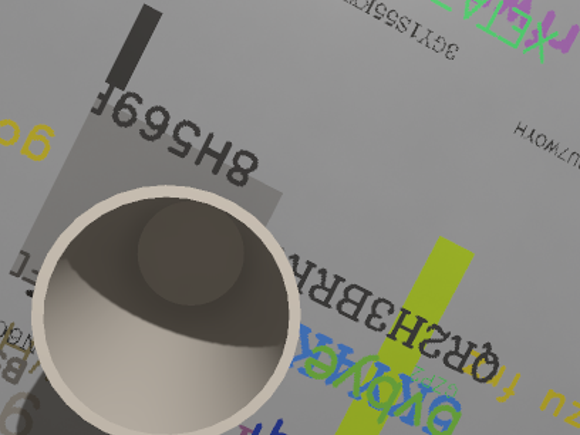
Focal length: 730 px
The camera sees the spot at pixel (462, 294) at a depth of 30.5 cm.
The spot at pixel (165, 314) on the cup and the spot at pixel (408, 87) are 13.1 cm apart.
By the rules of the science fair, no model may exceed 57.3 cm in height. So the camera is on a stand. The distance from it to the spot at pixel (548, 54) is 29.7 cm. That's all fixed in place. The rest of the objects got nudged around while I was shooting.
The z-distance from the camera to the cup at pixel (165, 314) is 27.7 cm.
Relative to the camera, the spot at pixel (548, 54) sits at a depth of 29.7 cm.
